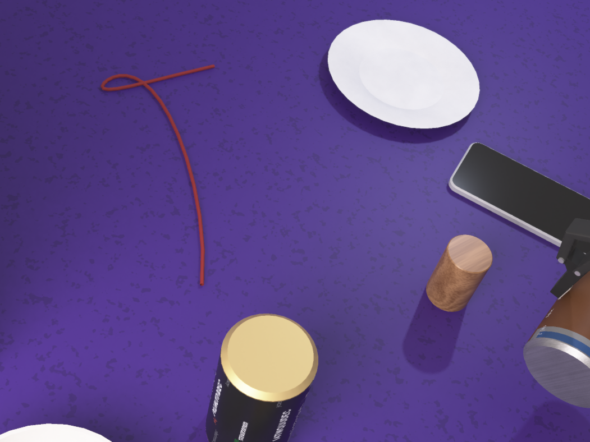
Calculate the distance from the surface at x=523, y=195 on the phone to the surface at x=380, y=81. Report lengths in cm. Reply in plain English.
Roughly 20.2 cm in a straight line.

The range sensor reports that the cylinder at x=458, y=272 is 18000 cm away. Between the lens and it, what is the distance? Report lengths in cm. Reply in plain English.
I think there's been a mix-up: it looks like 71.4 cm, not 18000 cm.

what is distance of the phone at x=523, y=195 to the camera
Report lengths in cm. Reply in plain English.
The depth is 85.2 cm.

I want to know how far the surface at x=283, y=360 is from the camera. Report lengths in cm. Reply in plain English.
56.1 cm from the camera.

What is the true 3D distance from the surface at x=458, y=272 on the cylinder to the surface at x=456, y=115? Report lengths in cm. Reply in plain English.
About 24.6 cm apart.

